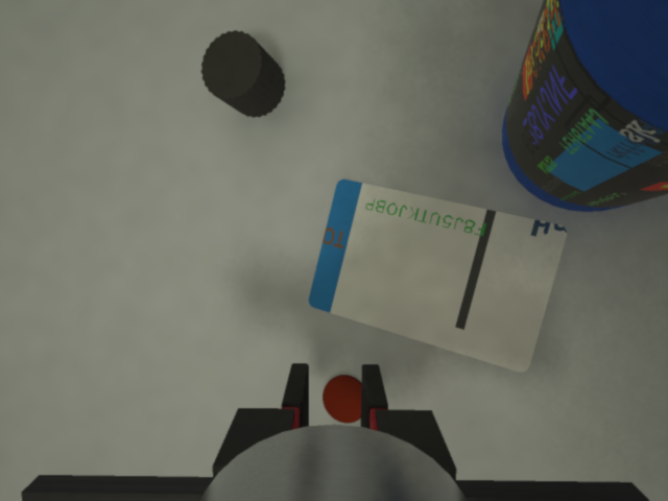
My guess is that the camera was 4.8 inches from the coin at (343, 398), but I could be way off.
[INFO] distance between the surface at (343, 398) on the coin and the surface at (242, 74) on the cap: 5.2 inches.
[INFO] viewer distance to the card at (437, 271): 6.1 inches.
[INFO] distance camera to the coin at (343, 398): 6.4 inches.
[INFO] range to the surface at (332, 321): 6.6 inches.
